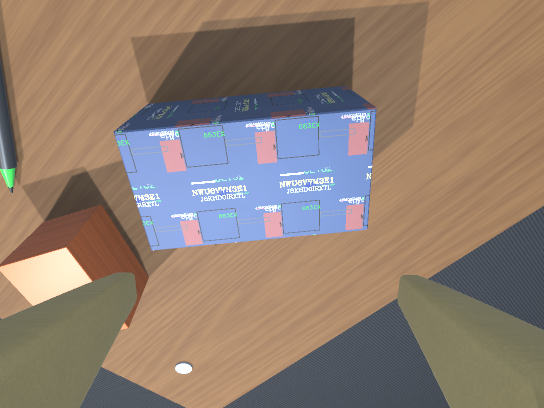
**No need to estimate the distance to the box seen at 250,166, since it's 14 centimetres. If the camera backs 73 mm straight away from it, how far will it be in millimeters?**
213 mm

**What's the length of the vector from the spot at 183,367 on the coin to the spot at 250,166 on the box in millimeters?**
approximately 221 mm

